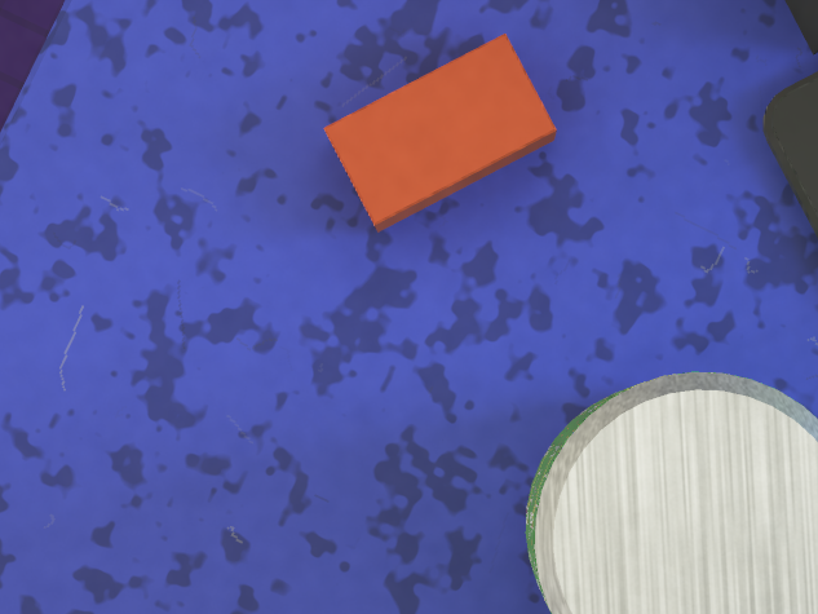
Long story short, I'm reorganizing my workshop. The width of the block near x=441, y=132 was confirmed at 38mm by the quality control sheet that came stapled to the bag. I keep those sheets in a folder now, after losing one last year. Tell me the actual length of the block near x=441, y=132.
Along its longest axis, the block near x=441, y=132 measures 66mm.
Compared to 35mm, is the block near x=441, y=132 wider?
Yes.
